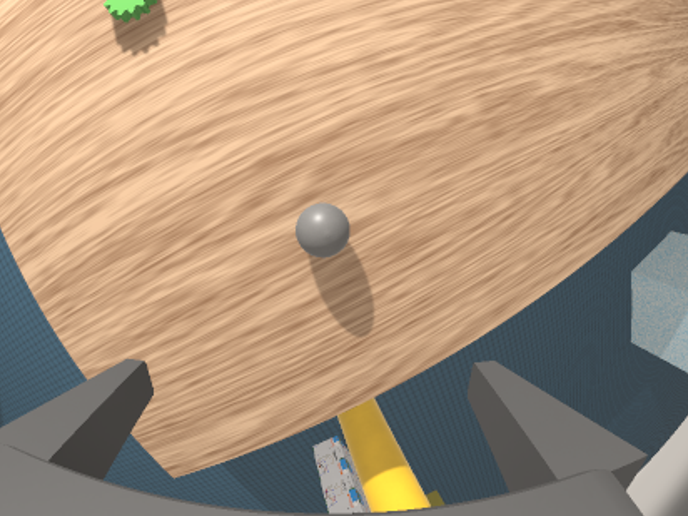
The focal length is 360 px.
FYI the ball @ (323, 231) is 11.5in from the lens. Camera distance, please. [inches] 11.5in
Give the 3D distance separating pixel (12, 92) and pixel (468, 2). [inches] 20.2in
